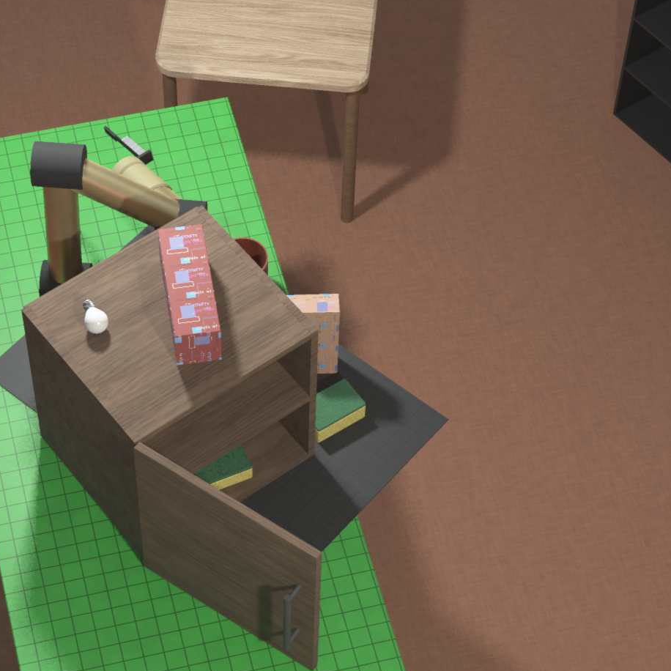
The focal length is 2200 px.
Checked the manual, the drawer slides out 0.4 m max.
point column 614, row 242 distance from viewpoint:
4.8 m
